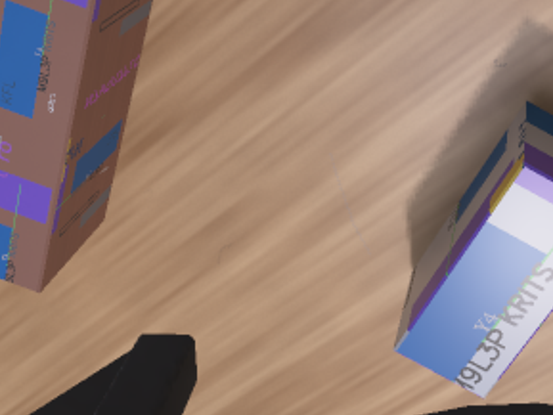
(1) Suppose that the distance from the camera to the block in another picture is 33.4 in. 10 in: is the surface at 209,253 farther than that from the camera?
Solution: Yes.
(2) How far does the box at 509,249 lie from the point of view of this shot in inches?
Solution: Approximately 9.3 in.
